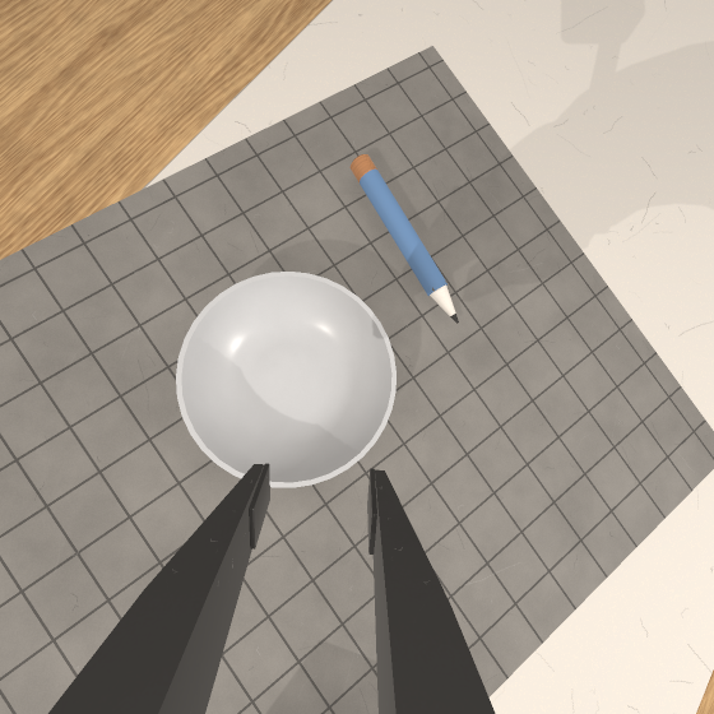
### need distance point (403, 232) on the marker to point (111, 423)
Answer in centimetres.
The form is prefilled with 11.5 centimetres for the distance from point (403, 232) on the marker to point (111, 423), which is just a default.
23

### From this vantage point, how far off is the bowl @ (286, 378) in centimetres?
26.7

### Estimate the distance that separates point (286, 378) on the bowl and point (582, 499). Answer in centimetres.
23.2

